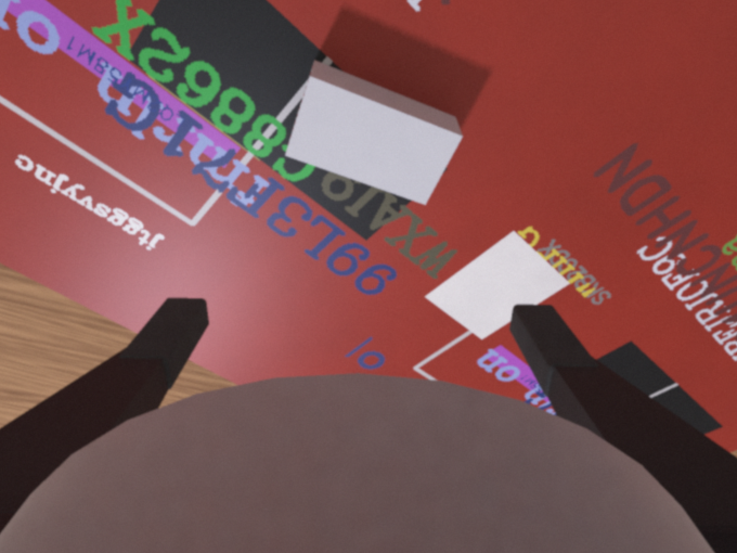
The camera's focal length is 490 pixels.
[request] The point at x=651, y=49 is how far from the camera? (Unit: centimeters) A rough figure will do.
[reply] 17 cm
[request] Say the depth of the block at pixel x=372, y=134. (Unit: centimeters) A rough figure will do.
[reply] 17 cm
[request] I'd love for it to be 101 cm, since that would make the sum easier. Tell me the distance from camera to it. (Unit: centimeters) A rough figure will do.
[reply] 17 cm
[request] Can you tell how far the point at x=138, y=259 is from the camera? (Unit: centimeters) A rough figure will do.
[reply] 22 cm
